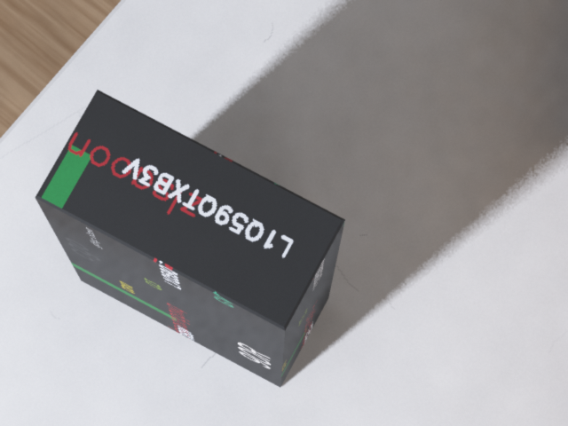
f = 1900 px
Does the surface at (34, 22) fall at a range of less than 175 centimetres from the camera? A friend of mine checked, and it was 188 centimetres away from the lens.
No.
